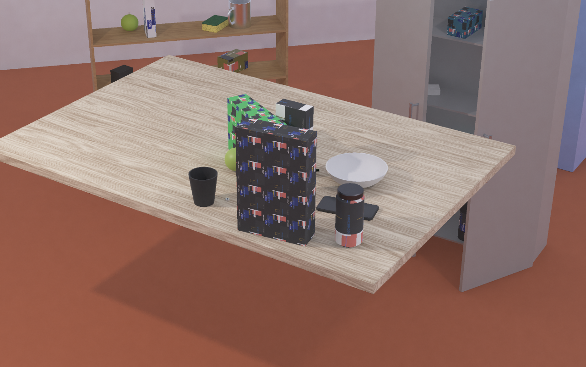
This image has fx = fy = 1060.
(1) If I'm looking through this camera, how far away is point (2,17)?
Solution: I'd say 5.23 m.
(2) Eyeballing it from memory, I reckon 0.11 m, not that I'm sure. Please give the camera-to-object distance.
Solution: Estimated at 5.23 m.
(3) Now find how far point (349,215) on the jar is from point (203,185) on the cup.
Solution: About 0.41 m apart.
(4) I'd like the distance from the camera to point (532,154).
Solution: The camera is 3.53 m from point (532,154).
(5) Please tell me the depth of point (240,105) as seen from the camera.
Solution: Depth: 2.89 m.
